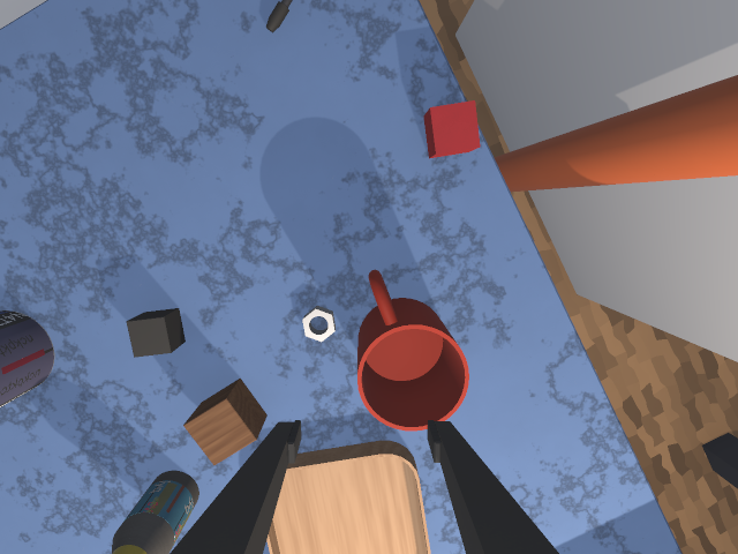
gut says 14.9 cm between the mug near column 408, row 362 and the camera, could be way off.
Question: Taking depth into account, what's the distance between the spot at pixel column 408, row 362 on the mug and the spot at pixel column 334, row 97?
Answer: 23.4 cm.

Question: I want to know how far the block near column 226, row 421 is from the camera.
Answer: 35.7 cm.

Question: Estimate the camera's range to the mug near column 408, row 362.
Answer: 39.3 cm.

